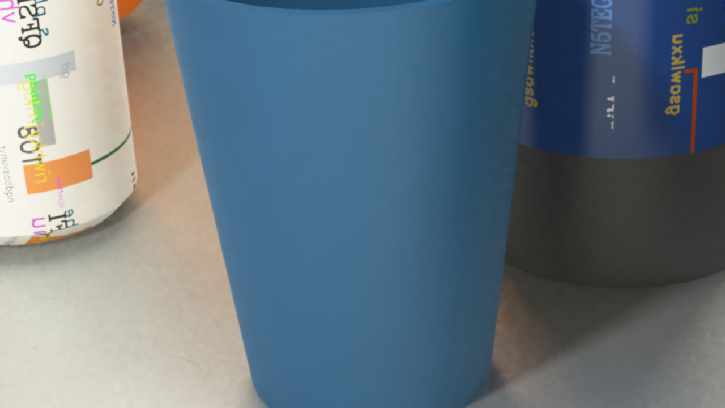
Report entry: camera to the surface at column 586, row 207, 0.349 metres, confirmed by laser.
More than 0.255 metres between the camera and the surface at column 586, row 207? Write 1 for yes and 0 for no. 1
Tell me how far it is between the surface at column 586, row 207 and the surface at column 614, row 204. 0.006 metres
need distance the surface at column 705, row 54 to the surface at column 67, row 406 0.146 metres
